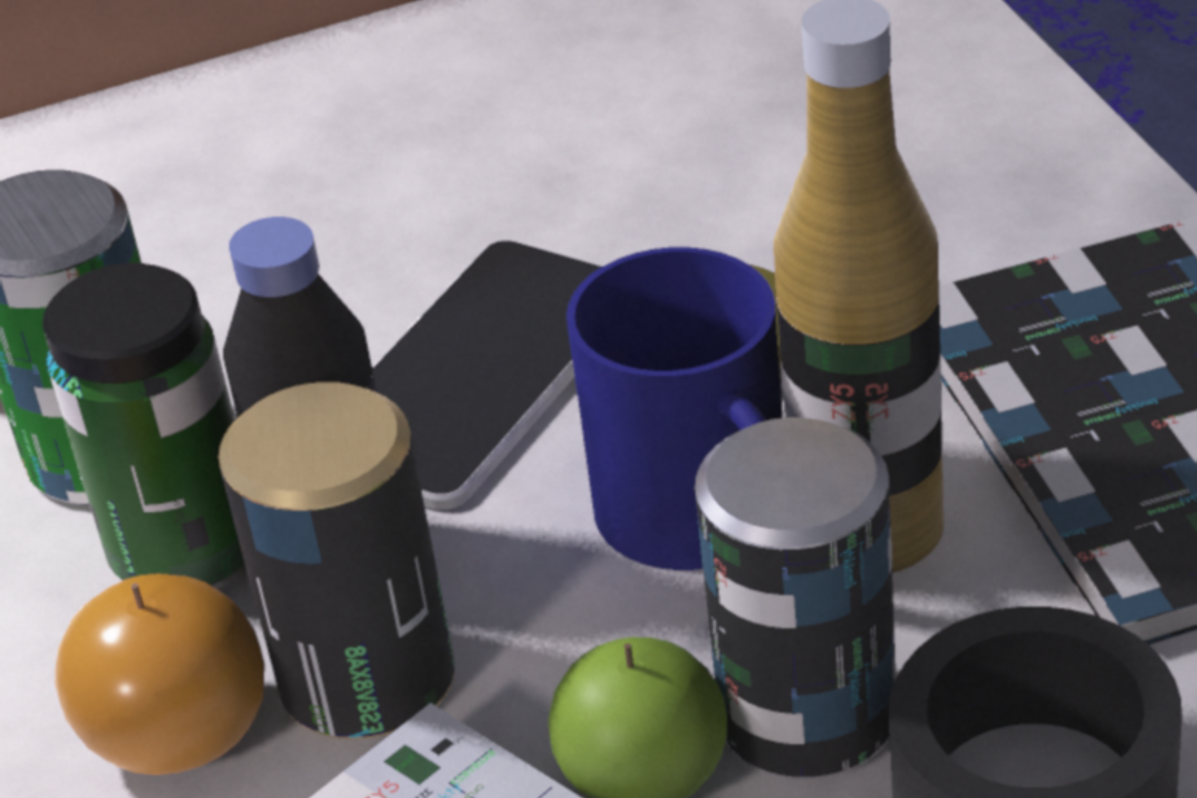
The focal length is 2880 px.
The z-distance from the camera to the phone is 47.4 in.
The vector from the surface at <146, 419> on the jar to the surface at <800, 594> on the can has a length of 10.4 in.
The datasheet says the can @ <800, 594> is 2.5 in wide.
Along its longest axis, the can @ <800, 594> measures 5.1 in.
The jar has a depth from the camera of 40.9 in.
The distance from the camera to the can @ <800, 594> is 37.9 in.
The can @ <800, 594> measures 2.5 in across.
